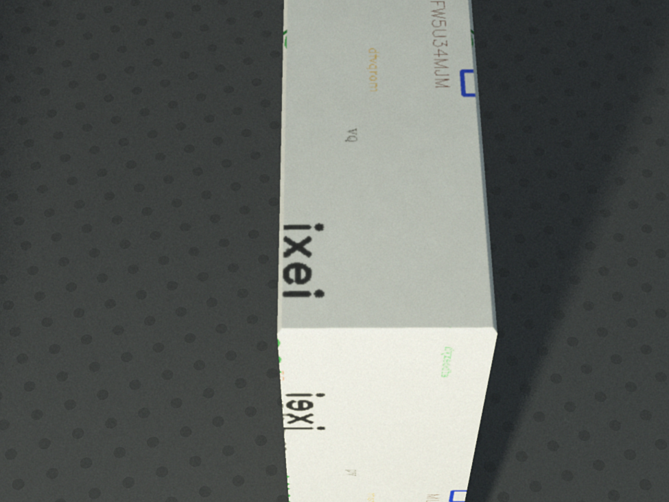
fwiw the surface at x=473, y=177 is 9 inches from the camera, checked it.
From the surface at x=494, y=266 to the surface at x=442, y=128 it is 6 inches.
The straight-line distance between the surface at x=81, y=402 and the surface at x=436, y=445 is 5 inches.
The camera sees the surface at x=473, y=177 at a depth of 9 inches.
